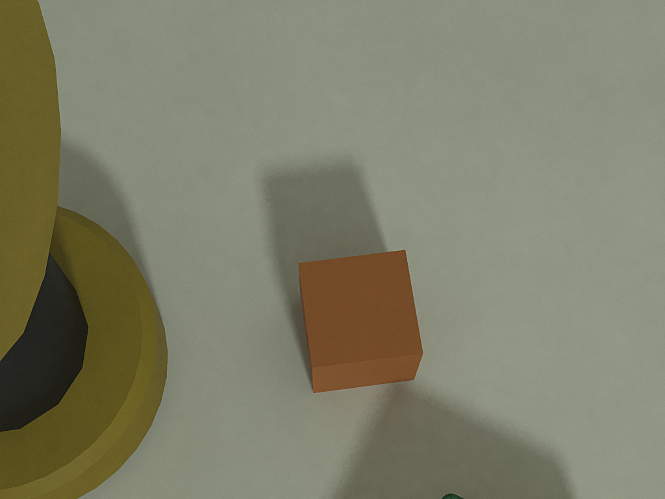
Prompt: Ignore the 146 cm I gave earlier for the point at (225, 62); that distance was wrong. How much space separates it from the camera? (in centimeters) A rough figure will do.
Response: 42 cm

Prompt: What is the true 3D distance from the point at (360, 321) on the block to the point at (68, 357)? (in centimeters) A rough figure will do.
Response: 9 cm

